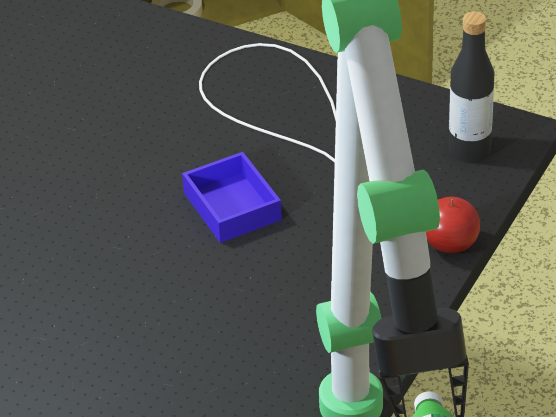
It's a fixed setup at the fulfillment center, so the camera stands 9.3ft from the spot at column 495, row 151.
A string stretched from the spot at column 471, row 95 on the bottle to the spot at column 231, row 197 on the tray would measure 1.2ft.
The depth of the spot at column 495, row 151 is 9.3ft.
